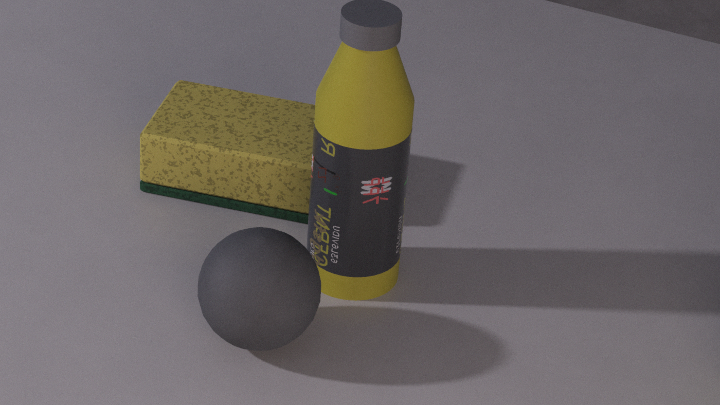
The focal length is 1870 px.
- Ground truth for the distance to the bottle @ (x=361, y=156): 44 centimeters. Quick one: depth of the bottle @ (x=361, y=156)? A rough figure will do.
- 44 centimeters
